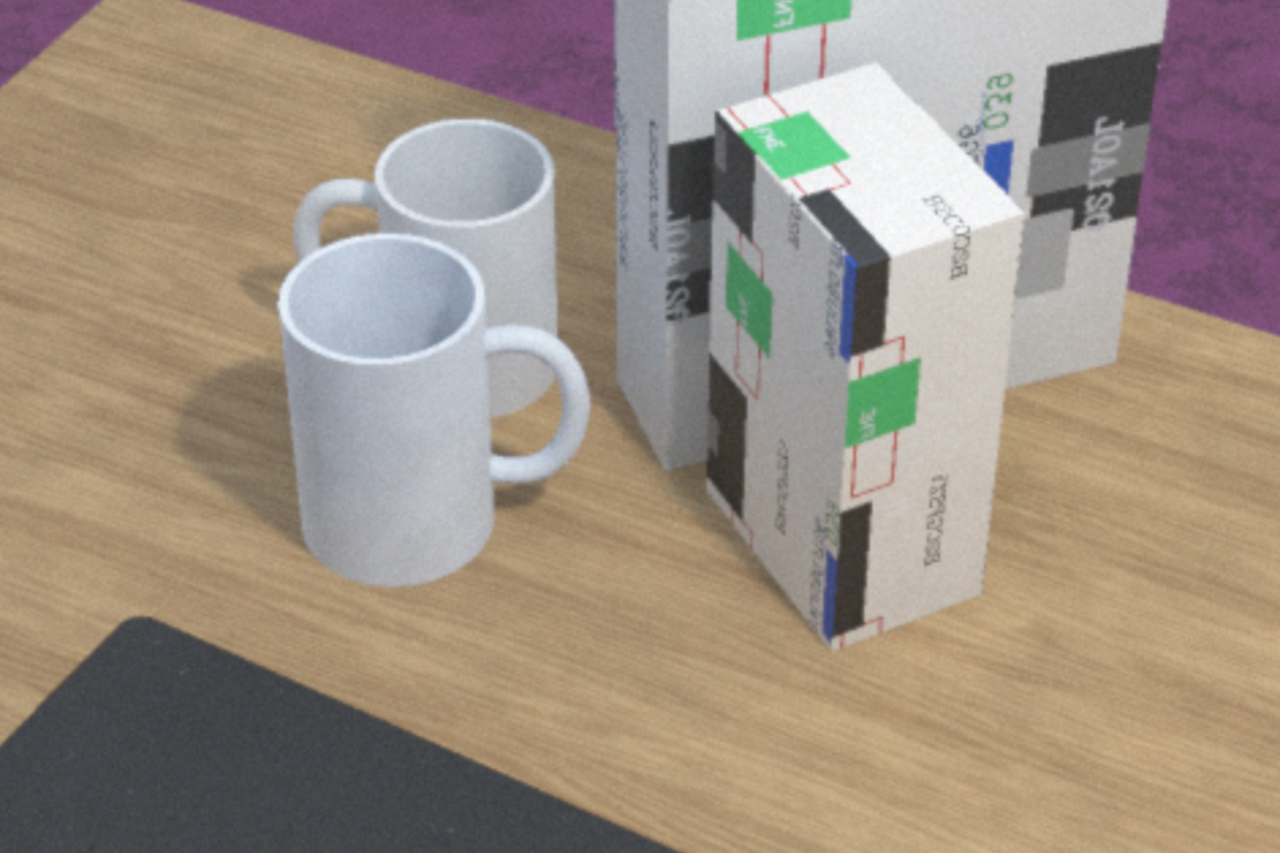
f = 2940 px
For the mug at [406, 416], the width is 11 centimetres.
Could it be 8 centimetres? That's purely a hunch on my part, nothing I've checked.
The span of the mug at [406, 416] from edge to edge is 11 centimetres.
